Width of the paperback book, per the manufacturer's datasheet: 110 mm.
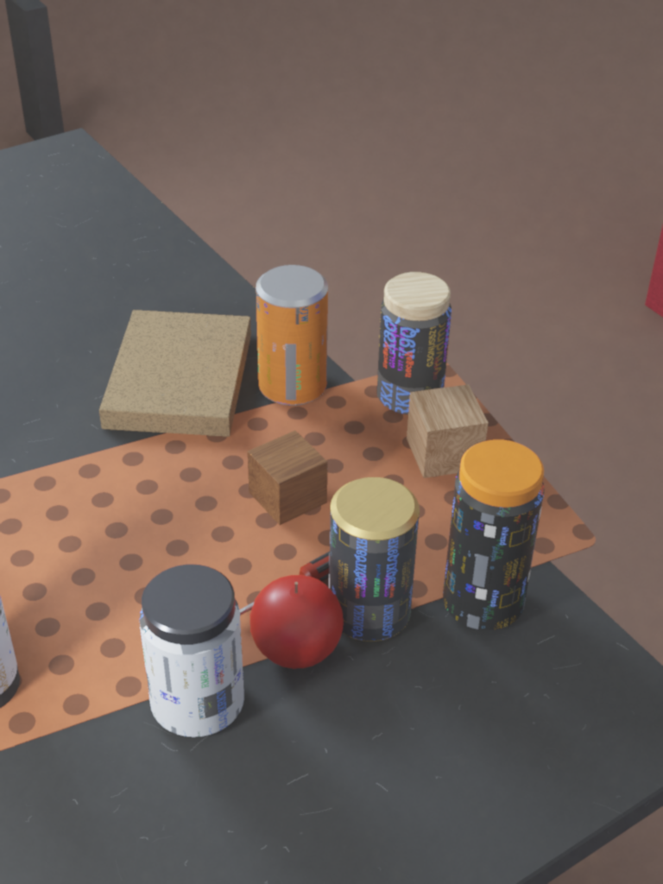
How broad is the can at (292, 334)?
Around 64 mm.
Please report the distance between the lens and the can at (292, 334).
Around 1133 mm.
